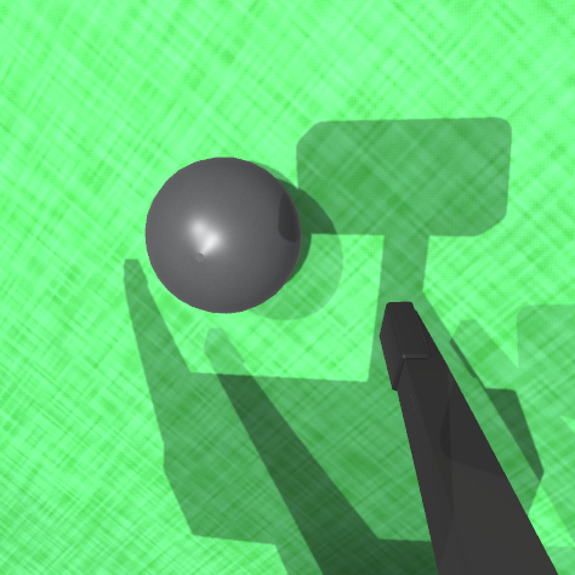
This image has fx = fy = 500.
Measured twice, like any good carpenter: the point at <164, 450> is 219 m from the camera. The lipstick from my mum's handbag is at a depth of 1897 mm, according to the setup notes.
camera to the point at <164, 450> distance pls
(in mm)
It looks closer to 219 mm, so I'd double-check that 219 m.

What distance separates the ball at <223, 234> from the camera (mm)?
133 mm

